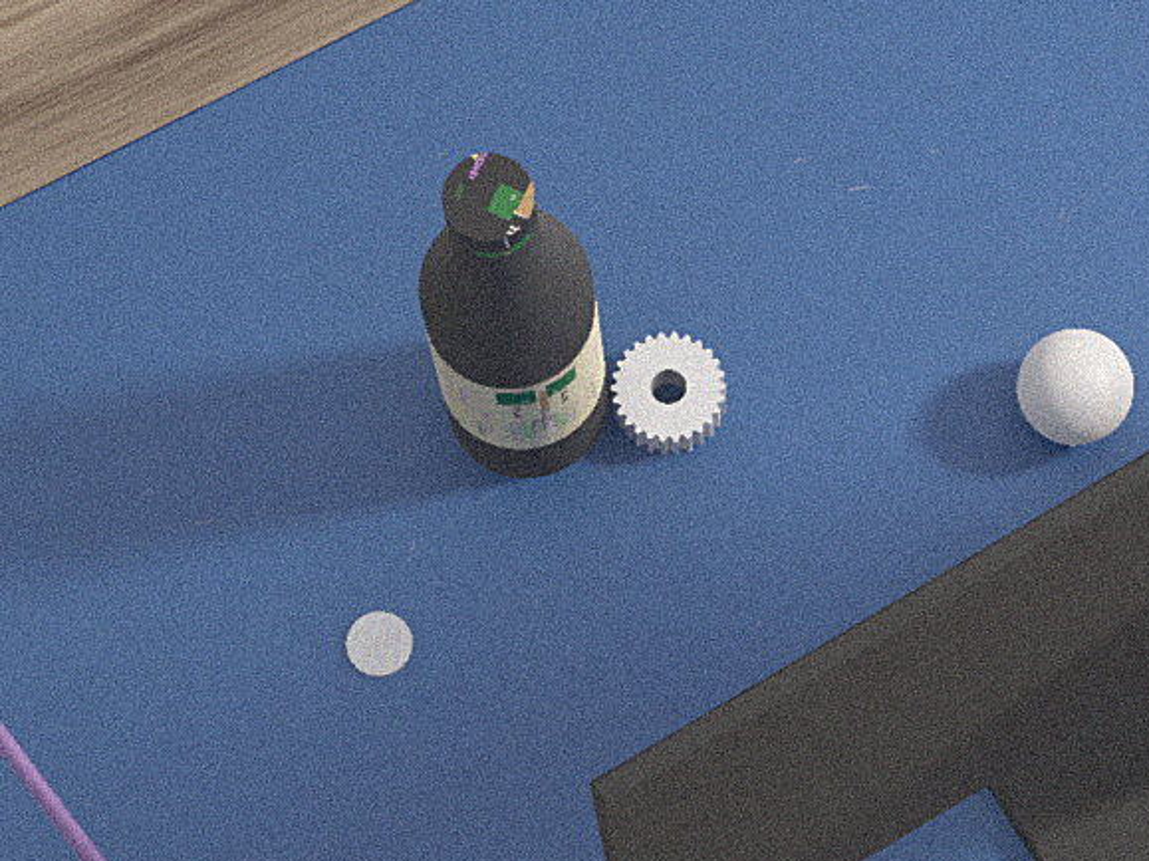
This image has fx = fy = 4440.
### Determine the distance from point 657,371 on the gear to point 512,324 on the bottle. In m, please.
0.15

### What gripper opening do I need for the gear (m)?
0.04

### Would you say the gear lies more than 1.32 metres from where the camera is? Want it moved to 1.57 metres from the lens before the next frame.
Yes

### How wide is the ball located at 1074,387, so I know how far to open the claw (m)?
0.04

